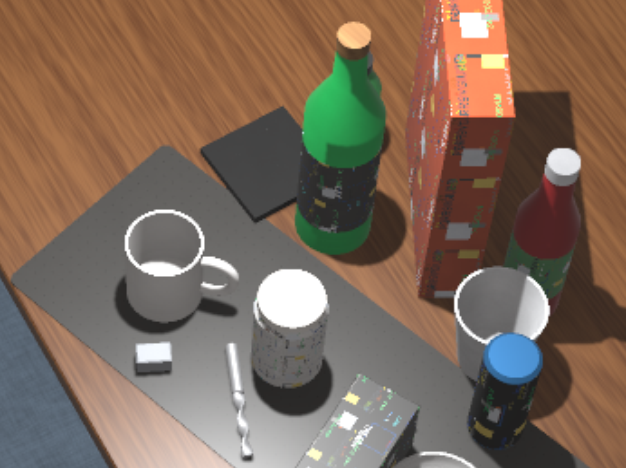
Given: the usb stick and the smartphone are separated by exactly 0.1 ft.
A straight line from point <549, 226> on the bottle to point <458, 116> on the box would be 0.6 ft long.
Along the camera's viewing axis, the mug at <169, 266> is 6.9 ft out.
